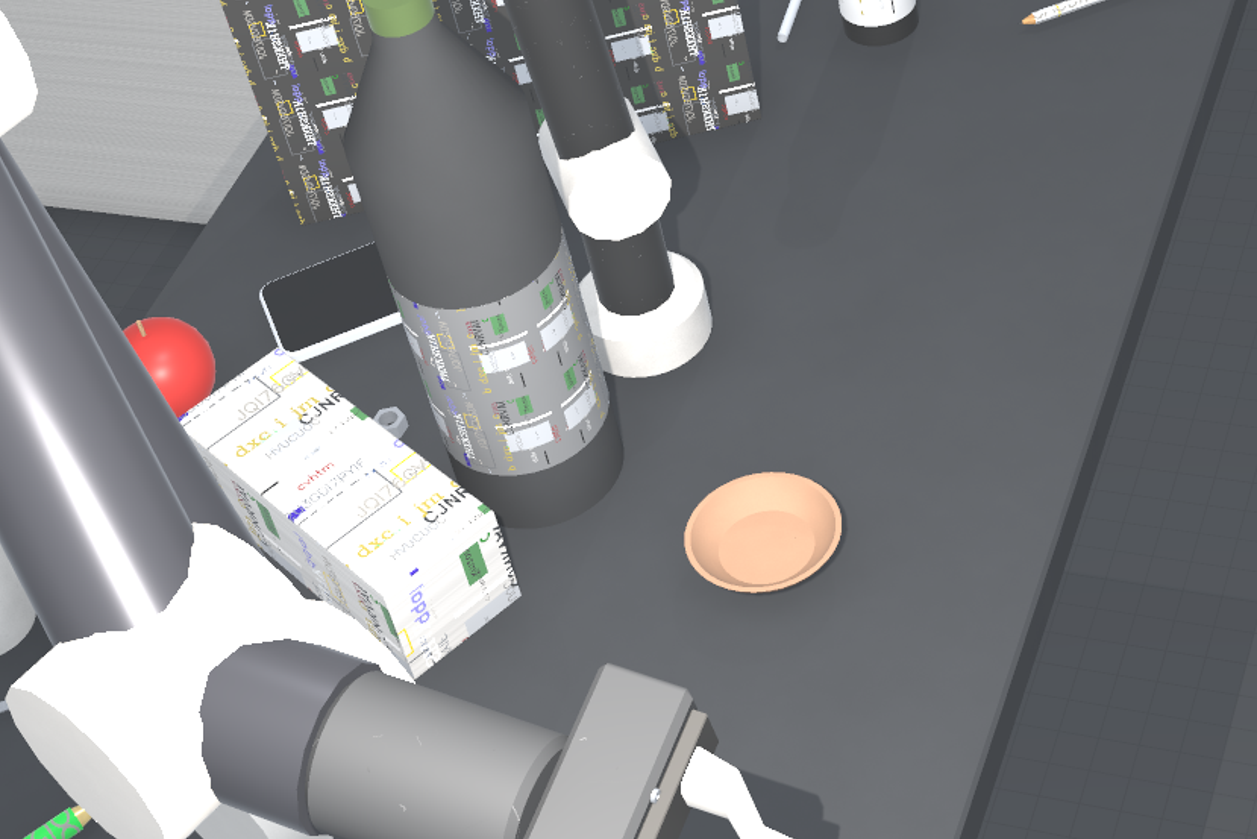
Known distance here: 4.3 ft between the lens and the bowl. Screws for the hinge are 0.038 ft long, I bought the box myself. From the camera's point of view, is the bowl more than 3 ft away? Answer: yes
